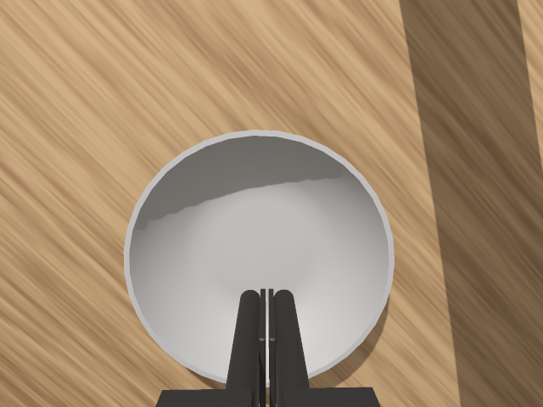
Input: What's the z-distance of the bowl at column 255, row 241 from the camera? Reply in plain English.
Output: Looks like 9.3 in.
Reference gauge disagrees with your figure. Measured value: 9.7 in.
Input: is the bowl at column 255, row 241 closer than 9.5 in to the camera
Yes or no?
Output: no
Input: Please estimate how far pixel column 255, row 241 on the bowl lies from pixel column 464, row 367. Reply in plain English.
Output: I get 6.9 in.
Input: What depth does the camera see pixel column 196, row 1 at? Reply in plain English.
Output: Depth: 8.8 in.
